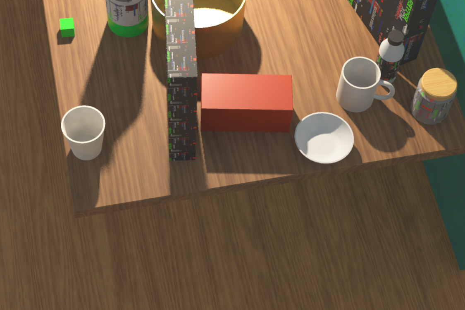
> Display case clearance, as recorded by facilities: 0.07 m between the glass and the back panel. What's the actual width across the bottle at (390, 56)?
approx. 0.05 m
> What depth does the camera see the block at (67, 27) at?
approx. 2.13 m
